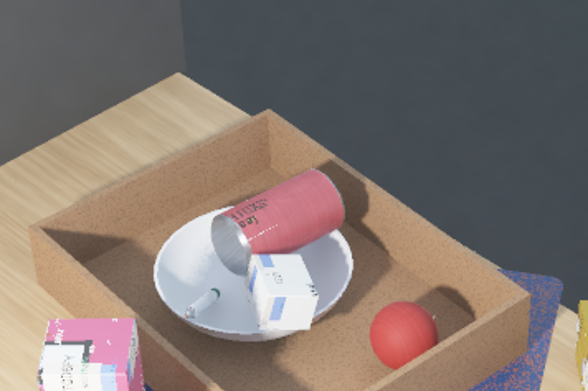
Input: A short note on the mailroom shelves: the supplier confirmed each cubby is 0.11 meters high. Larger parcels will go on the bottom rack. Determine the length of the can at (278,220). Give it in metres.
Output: 0.13
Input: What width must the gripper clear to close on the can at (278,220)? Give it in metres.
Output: 0.06
